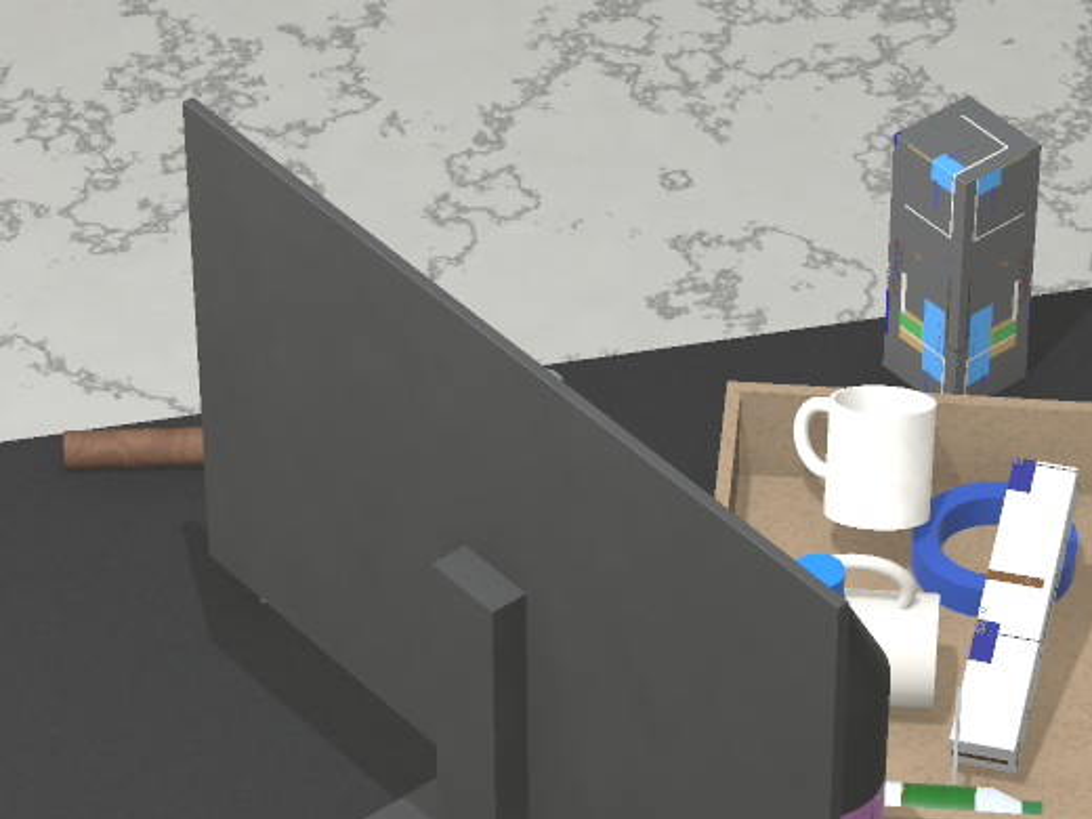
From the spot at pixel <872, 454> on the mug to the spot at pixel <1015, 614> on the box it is 16 centimetres.
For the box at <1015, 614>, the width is 4 centimetres.
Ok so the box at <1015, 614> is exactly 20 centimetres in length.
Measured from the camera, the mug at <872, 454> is 362 centimetres away.
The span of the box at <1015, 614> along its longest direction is 20 centimetres.
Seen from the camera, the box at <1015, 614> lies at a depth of 354 centimetres.
